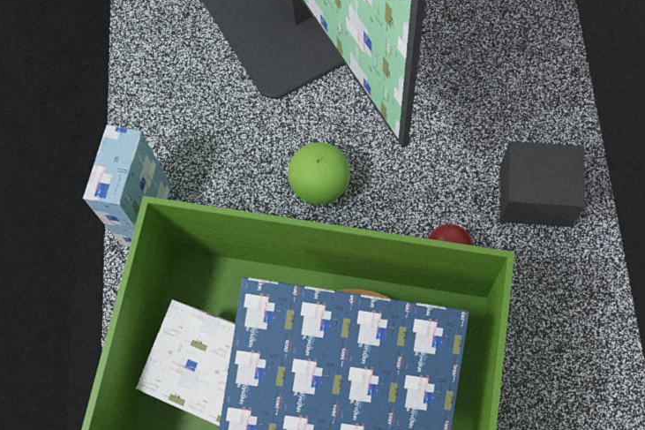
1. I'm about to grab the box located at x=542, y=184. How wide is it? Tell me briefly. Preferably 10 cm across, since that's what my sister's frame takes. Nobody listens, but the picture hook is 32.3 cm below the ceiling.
My estimate is 9.8 cm.
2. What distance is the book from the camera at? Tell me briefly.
I'd say 89.6 cm.
